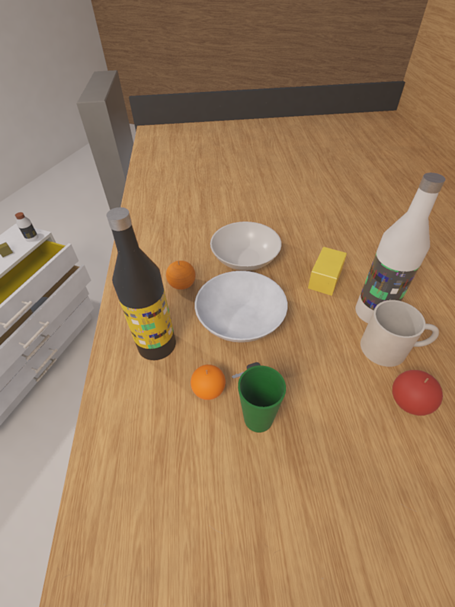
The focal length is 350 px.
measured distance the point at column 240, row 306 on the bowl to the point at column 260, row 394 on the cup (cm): 22.7
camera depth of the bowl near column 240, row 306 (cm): 74.5
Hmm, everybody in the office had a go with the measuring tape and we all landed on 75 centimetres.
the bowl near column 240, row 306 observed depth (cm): 75
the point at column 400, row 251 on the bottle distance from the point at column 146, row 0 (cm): 320.5
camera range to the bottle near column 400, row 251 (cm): 57.5
